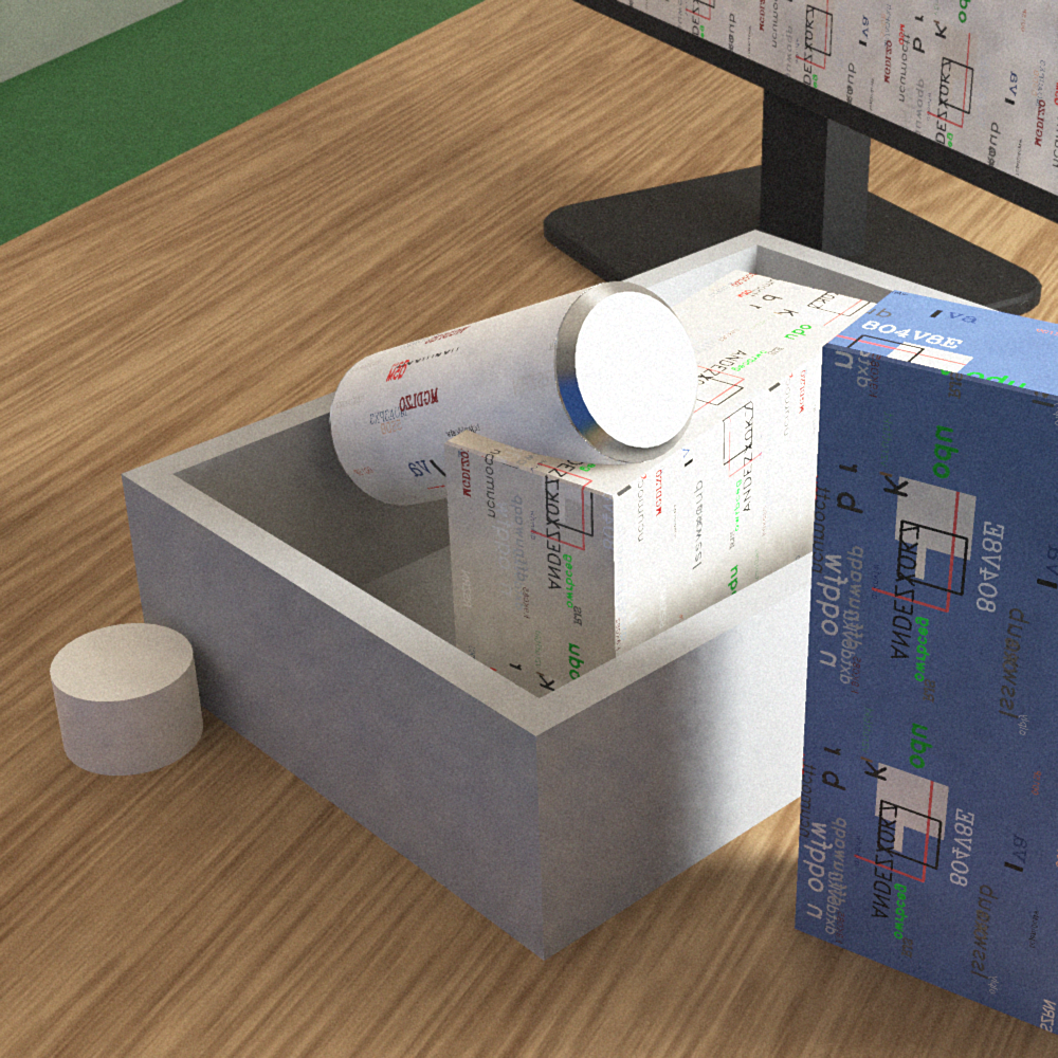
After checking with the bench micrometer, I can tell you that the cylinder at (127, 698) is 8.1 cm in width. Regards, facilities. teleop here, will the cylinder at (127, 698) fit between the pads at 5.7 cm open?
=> nope
